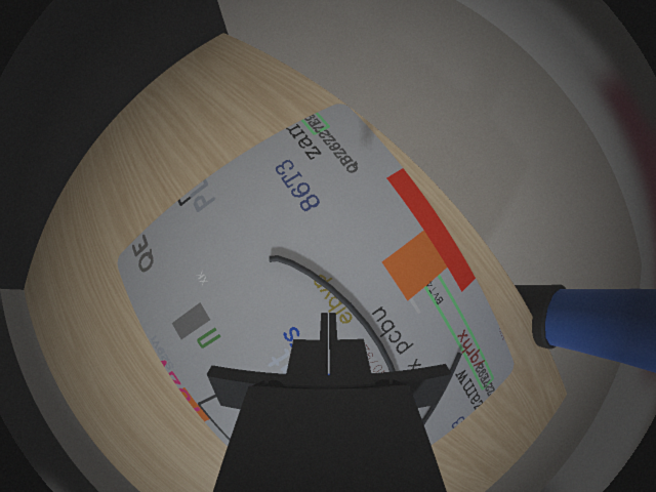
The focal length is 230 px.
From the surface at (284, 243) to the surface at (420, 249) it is 129 mm.
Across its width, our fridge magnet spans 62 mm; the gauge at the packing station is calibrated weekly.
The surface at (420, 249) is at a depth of 210 mm.
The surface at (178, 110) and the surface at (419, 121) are 1405 mm apart.
